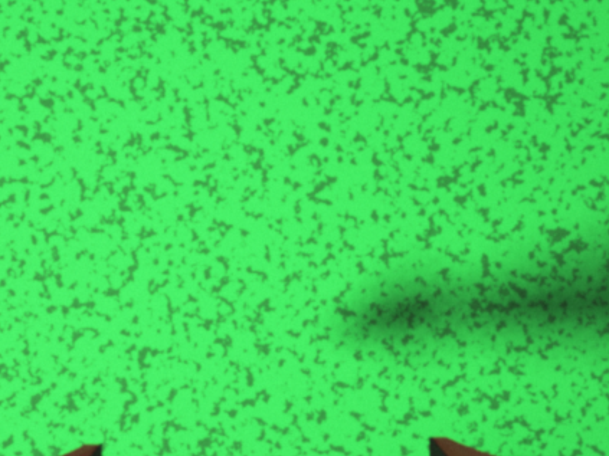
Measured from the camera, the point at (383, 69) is 26.7 centimetres away.
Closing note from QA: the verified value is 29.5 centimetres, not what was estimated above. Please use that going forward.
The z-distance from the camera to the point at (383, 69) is 29.5 centimetres.
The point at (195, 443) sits 29 centimetres from the camera.
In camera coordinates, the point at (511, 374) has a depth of 30.3 centimetres.
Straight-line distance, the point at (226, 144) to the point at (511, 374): 18.4 centimetres.
